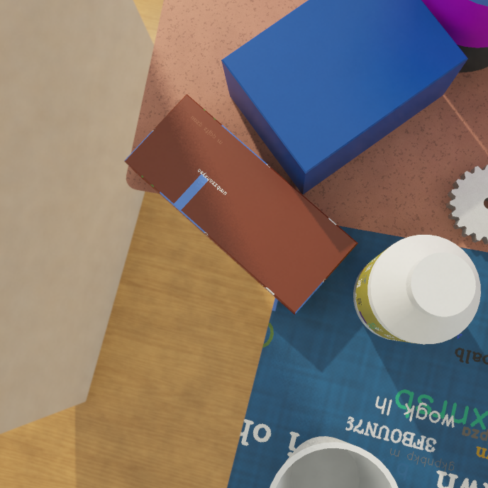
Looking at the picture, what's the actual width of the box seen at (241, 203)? 0.059 metres
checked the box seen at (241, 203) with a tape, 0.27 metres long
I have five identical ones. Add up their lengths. 1.35 metres
